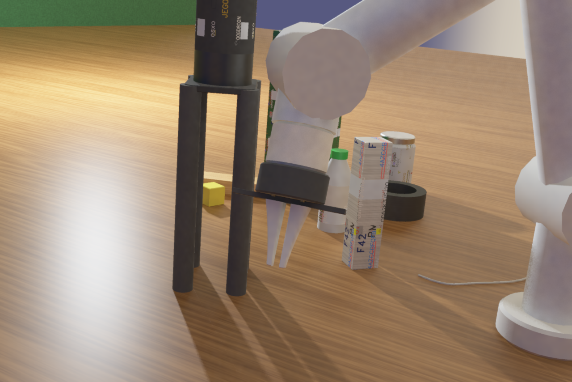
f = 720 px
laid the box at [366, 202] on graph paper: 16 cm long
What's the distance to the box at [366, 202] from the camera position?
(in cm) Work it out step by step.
Actual size = 16.0 cm (your figure)
Endpoints: (360, 269), (373, 136)
Size in pixels = sqrt((373 - 360)**2 + (269 - 136)**2) = 134 px
Distance from the camera = focal length * actual size / size in pixels = 720 * 16.0 / 134 = 86.0 cm
